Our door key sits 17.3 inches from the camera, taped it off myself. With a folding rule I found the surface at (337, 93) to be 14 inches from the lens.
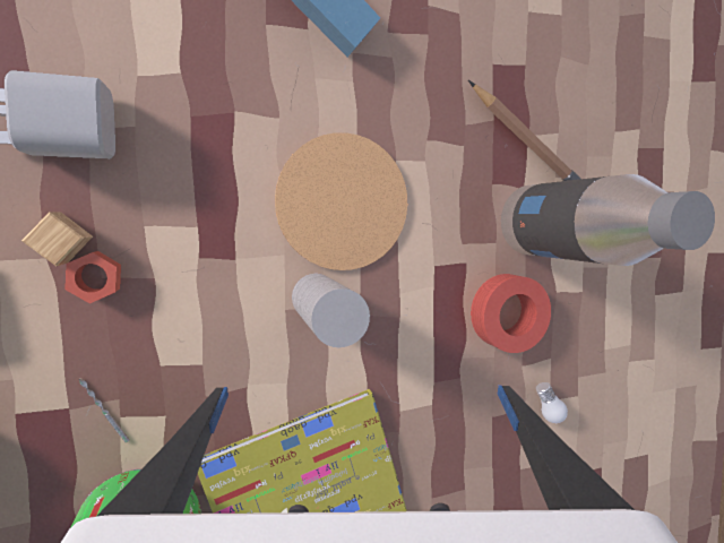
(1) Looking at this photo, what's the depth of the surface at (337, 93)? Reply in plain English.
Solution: The range from the camera to the surface at (337, 93) is 14 inches.
